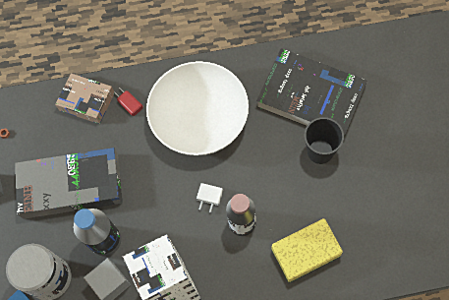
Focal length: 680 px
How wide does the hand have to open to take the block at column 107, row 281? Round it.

~5 centimetres.

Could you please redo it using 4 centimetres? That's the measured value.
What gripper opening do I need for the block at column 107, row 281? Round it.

4 centimetres.

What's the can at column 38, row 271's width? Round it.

~6 centimetres.

